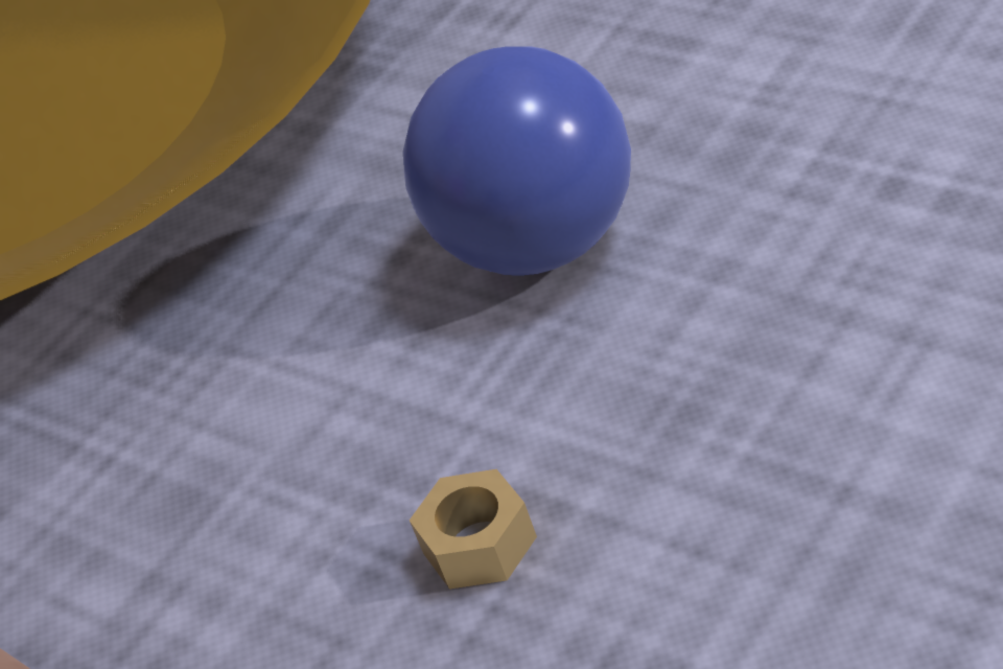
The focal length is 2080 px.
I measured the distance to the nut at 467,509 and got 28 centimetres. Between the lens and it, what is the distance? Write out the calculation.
Distance = 28.0 cm (your figure)
There's nothing to calculate: the depth is 28.0 cm.
